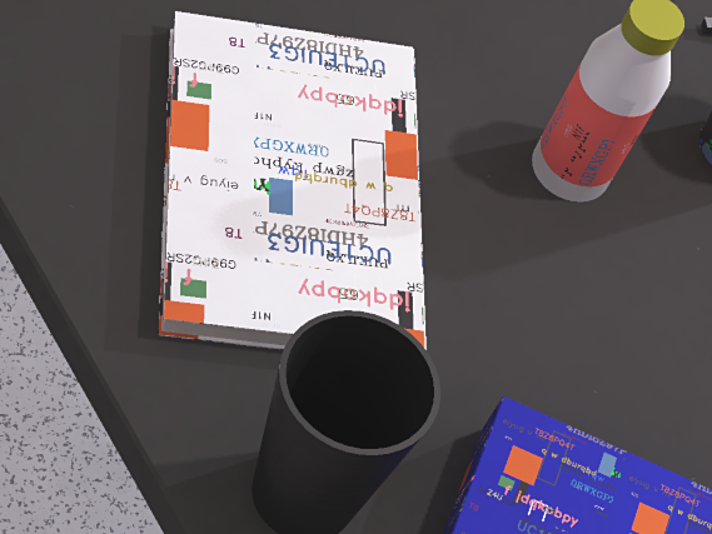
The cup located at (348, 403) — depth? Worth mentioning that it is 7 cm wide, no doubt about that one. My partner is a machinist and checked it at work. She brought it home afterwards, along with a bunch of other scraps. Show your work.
True size = 7.0 cm, as given
Edges: (276, 376), (391, 473)
Size in pixels = √((391 − 276)² + (473 − 376)²) = 150 px
Focal length ≈ 2120 px
Distance from the camera = focal length × true size / size in pixels = 2120 × 7.0 / 150 = 98.9 cm
